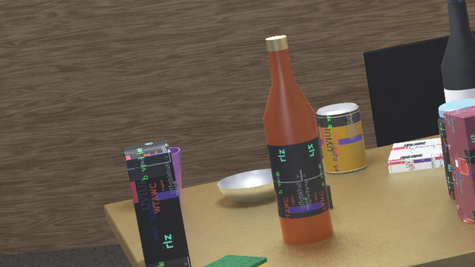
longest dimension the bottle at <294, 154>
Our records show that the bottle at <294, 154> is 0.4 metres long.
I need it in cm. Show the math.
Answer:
True size ≈ 40.0 cm (from the question)
So the length is 40.0 cm.
